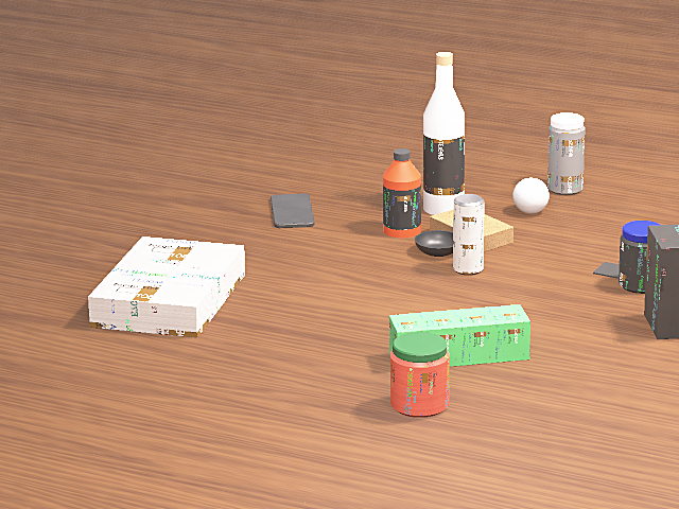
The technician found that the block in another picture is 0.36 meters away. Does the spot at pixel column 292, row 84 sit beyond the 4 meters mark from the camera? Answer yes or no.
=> yes
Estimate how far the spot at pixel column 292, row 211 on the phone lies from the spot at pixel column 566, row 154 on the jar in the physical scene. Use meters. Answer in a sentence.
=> The spot at pixel column 566, row 154 on the jar and the spot at pixel column 292, row 211 on the phone are 0.53 meters apart.
